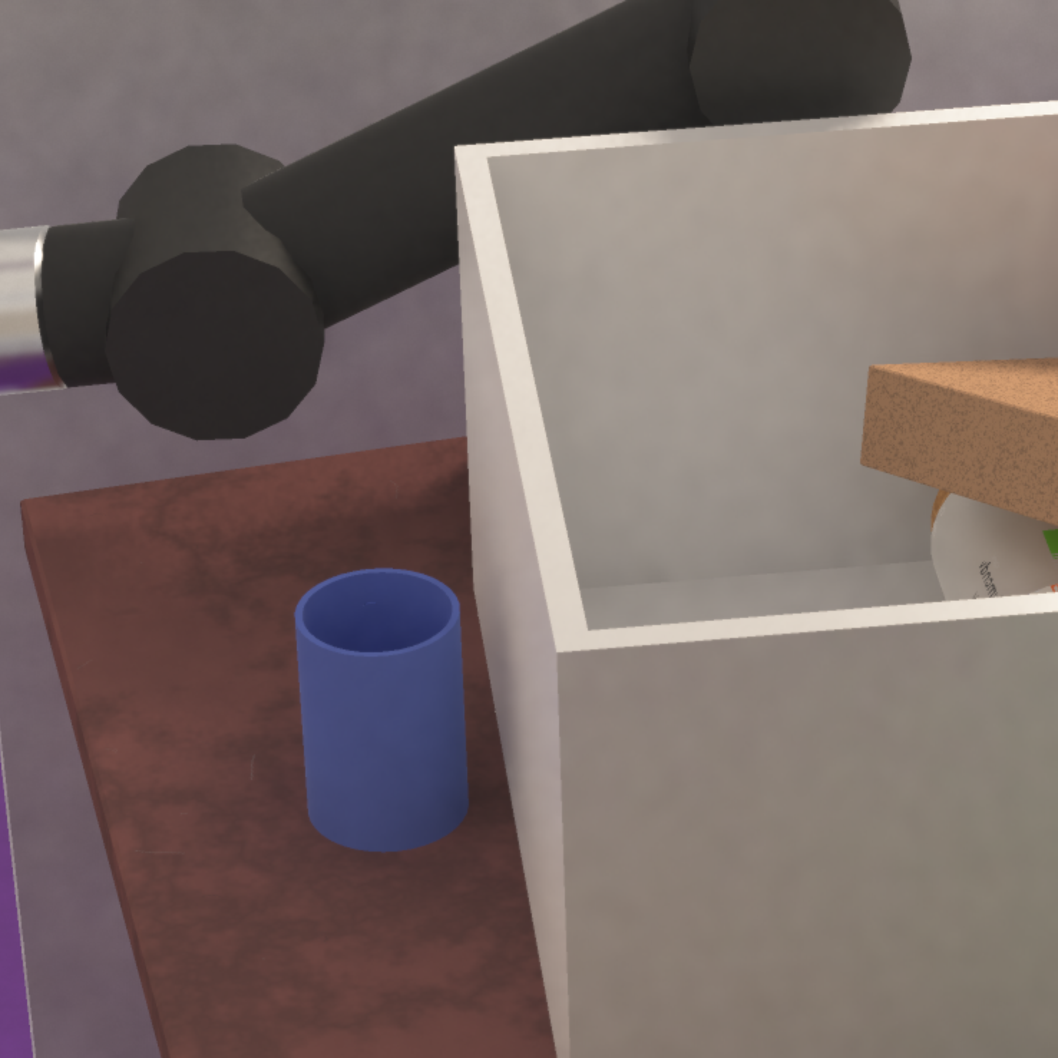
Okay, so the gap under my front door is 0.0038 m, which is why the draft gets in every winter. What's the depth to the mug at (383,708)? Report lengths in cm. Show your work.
Actual size ≈ 11.5 cm
Edges: (375, 570), (389, 850)
Apparent size = √((389 − 375)² + (850 − 570)²) = 280 px
Focal length ≈ 4650 px
Depth = focal length × actual size / apparent size = 4650 × 11.5 / 280 = 191.0 cm
